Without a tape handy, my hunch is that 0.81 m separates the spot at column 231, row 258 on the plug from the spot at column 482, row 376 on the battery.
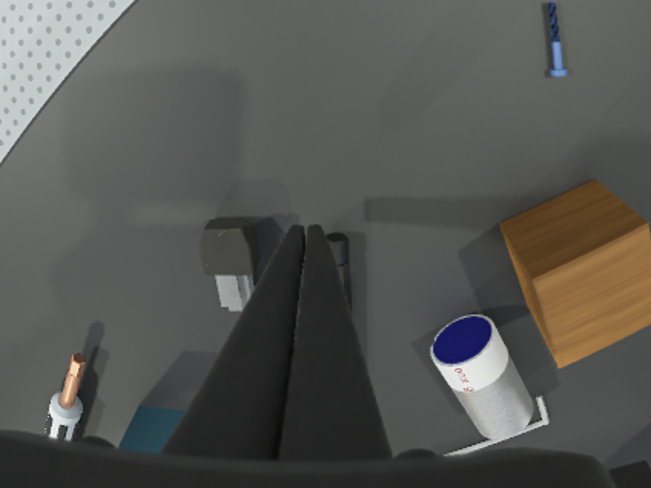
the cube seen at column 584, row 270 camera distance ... 0.125 m.
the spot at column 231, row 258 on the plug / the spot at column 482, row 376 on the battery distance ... 0.097 m.
